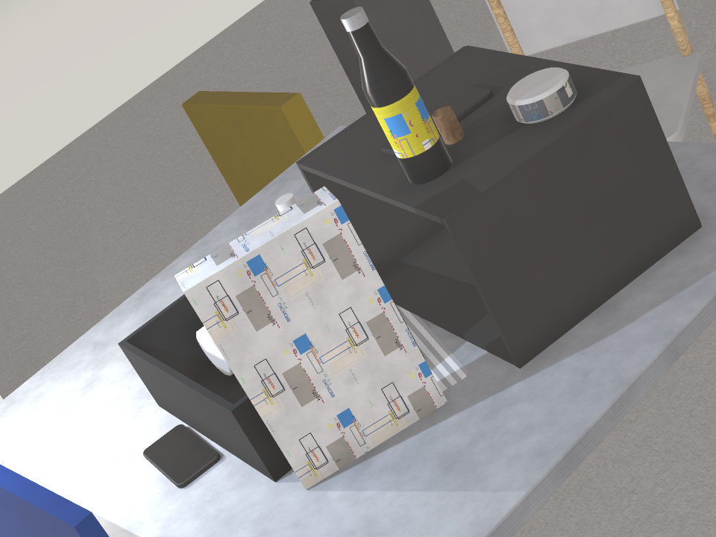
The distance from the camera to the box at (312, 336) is 5.7 ft.
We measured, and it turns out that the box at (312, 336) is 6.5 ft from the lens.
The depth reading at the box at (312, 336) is 6.5 ft.
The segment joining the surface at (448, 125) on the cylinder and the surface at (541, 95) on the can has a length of 0.5 ft.
